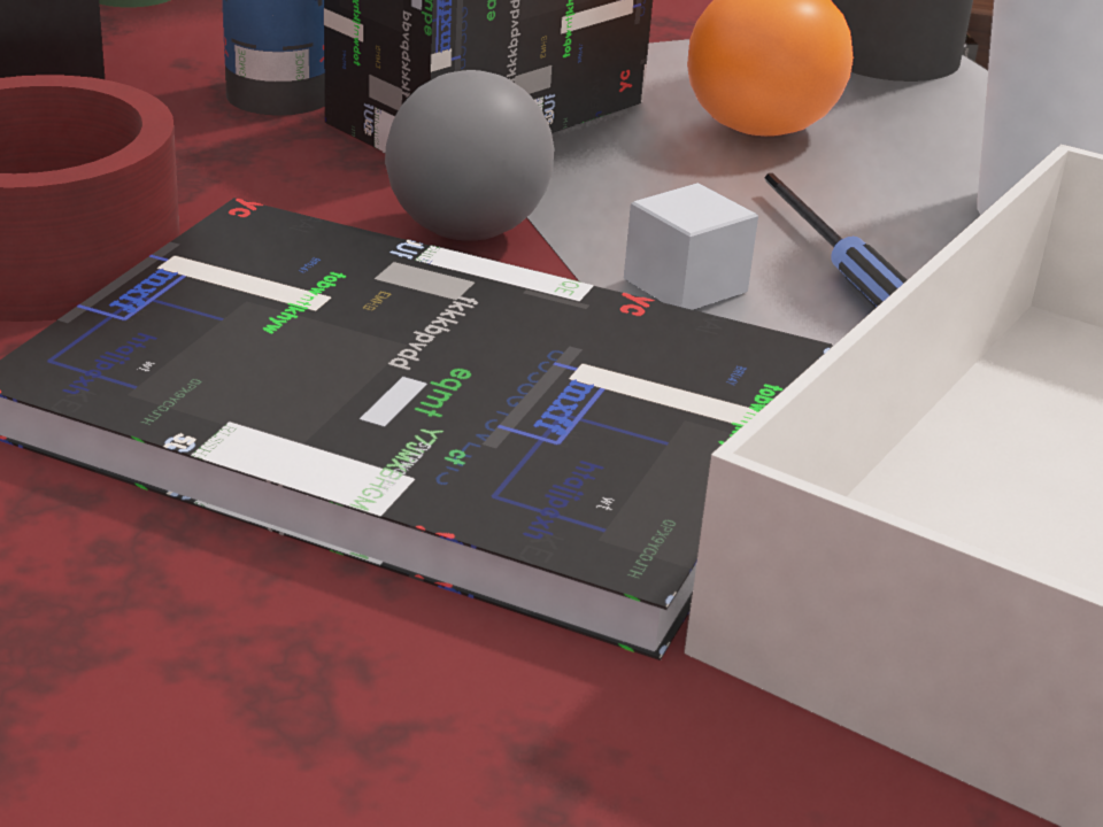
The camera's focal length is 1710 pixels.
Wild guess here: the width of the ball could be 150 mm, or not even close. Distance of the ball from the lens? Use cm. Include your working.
Actual size ~ 5.7 cm
Endpoints: (386, 155), (553, 155)
Size in the image = 553 - 386 = 167 px
Distance = focal length * actual size / size in the image = 1710 * 5.7 / 167 = 58.4 cm
